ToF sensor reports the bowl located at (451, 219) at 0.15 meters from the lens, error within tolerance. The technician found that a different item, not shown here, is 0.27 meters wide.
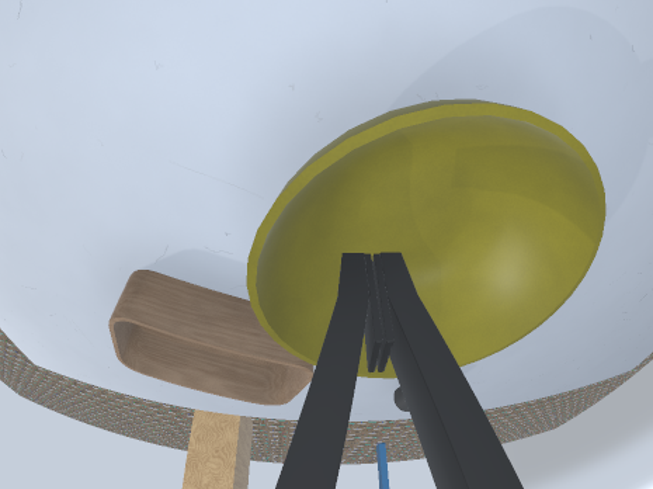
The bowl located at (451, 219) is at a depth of 0.15 meters.
